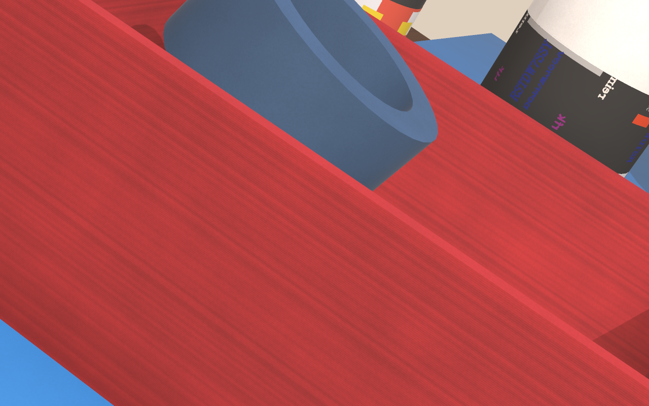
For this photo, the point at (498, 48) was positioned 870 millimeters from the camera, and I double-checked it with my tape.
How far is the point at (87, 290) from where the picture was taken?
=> 260 millimeters.
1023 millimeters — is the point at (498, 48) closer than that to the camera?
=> Yes.
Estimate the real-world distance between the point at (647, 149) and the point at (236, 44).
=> 625 millimeters.
